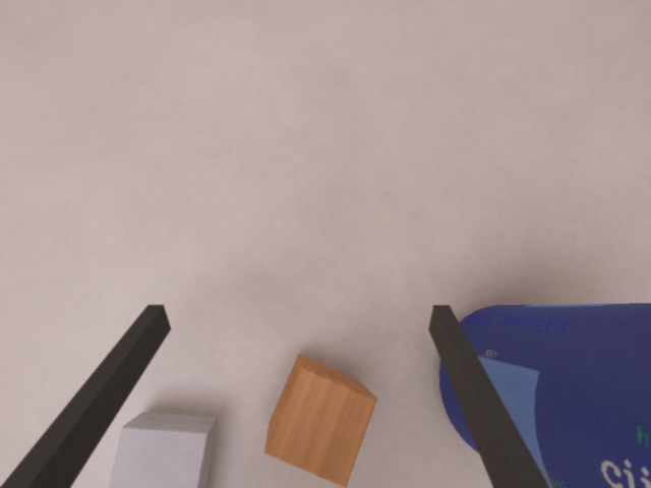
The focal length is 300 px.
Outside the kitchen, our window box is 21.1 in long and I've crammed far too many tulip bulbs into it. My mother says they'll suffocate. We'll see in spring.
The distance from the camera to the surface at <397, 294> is 6.2 in.
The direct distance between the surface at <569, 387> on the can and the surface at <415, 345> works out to 3 in.
